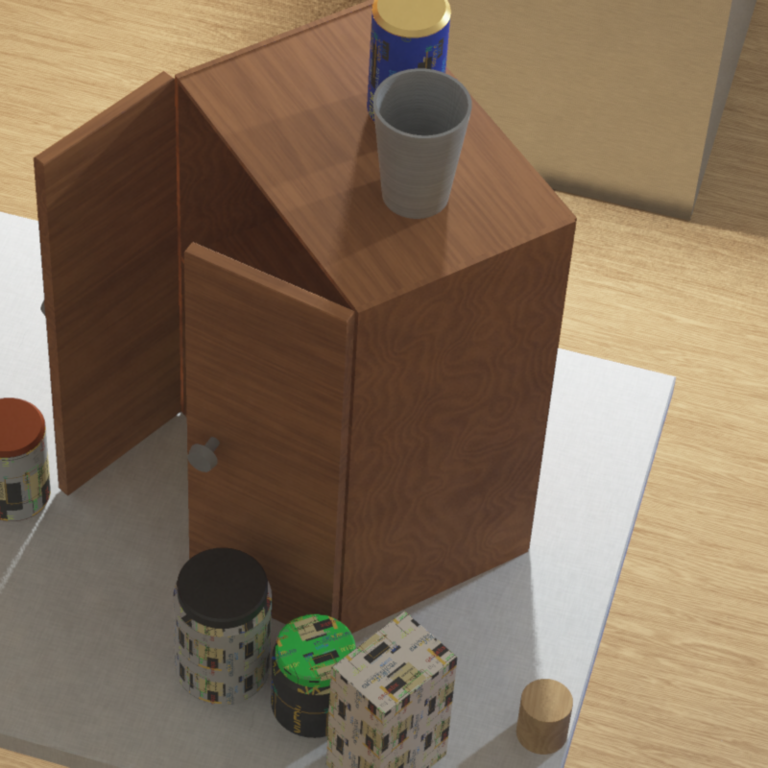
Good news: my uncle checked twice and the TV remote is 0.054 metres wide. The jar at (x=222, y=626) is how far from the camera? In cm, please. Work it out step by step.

Physical size ≈ 8.7 cm
Opposite edges: (174, 626), (270, 626)
Size in the image = 270 - 174 = 96 px
Focal length ≈ 2760 px
Depth = focal length · physical size / size in the image = 2760 · 8.7 / 96 = 250.1 cm
